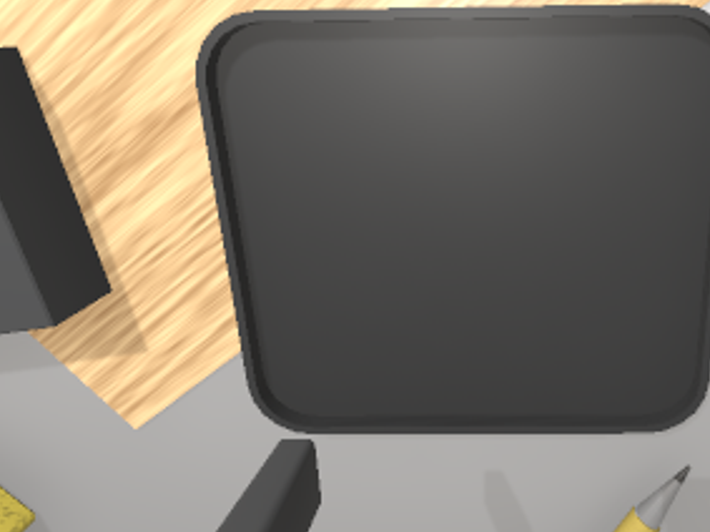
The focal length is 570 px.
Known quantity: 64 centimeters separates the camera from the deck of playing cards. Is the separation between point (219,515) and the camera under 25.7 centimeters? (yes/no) no
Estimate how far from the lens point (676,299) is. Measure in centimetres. It's roughly 20.3 centimeters from the lens.
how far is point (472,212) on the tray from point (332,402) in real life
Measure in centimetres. Somewhere around 10.5 centimeters.
